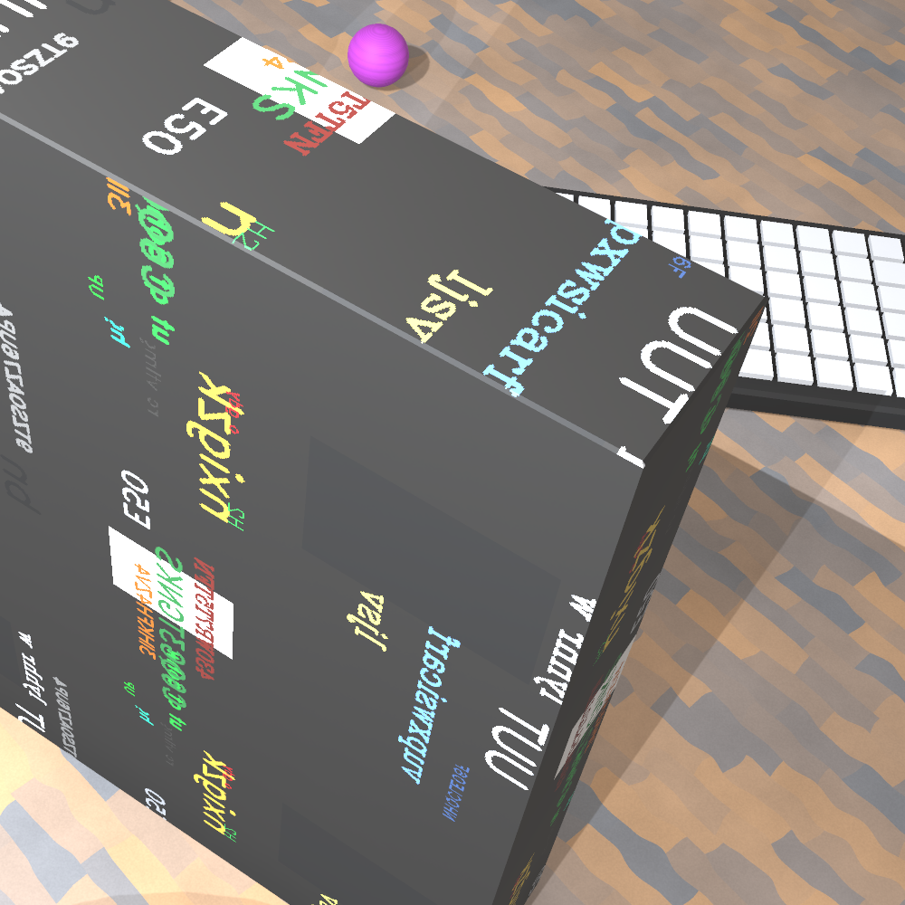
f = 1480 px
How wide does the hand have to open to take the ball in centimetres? 3.3
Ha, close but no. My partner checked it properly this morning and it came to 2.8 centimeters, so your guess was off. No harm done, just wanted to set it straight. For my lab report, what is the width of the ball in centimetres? 2.8
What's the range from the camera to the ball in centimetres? 68
